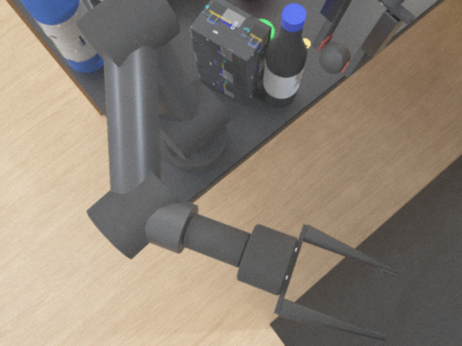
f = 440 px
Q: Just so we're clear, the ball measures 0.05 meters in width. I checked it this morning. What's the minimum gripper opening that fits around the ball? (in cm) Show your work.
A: True size = 5.0 cm (your figure)
So the width is 5.0 cm.
